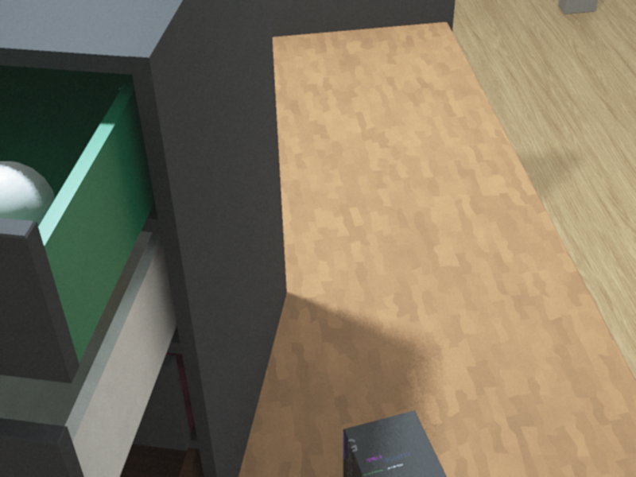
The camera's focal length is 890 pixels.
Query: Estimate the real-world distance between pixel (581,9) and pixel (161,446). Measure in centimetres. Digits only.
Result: 255.1
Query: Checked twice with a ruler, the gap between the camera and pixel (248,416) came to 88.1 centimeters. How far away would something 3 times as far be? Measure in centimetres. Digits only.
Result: 264.3
